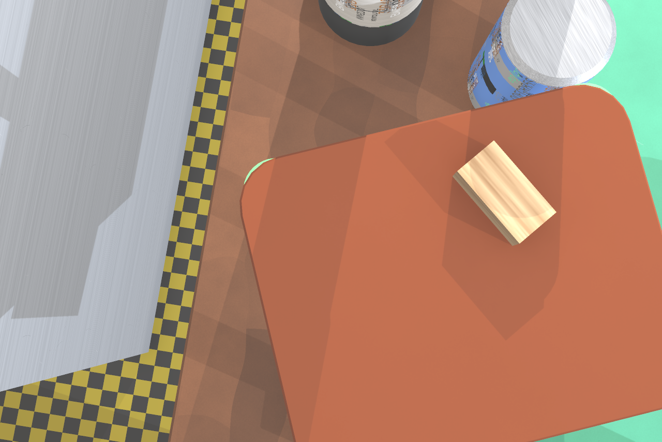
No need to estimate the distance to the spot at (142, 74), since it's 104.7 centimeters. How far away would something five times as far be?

523.5 centimeters

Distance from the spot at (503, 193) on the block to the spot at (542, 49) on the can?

14.5 centimeters

